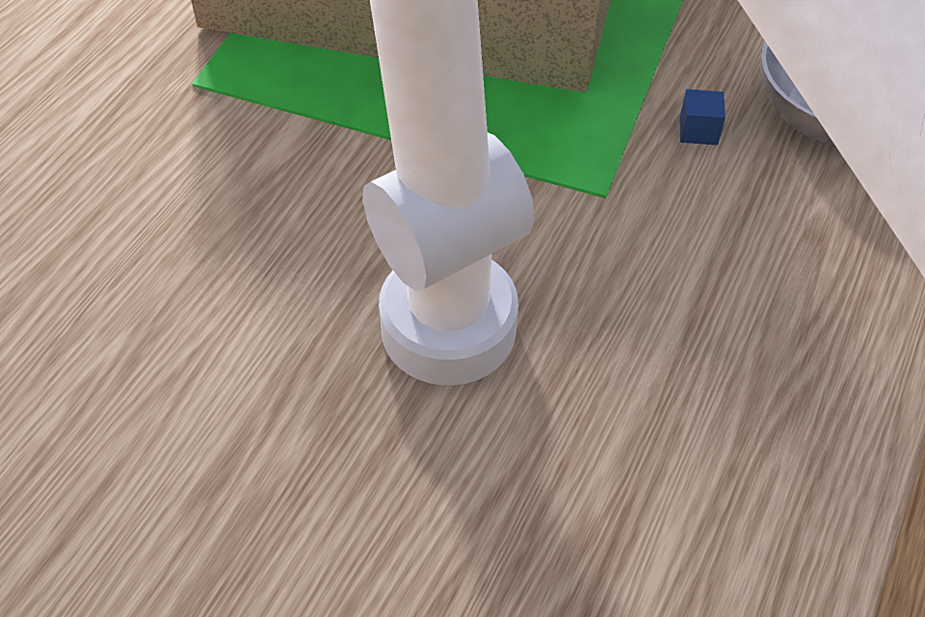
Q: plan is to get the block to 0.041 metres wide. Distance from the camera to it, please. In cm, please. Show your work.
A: Actual span ~ 3.0 cm
Endpoints: (680, 115), (724, 118)
Span in the image = sqrt((724 - 680)**2 + (118 - 115)**2) = 44 px
Focal length ~ 1090 px
Distance from the camera = focal length * actual span / span in the image = 1090 * 3.0 / 44 = 74.3 cm
